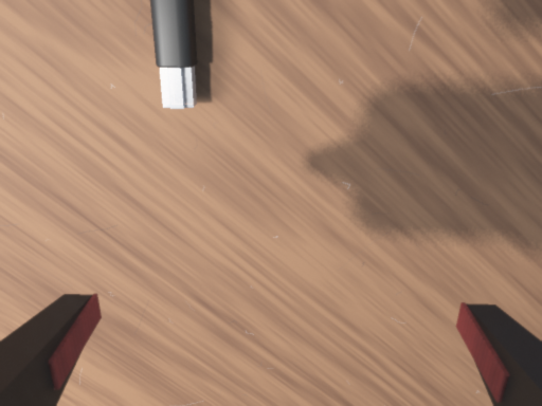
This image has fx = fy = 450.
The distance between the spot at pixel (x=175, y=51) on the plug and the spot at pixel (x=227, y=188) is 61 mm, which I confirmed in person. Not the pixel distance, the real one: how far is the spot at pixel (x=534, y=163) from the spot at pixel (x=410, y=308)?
84 mm

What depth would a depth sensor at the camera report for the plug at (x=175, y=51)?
158 mm

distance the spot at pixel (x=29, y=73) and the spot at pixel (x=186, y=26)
70 mm

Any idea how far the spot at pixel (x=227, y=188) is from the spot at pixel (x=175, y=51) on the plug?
61 mm

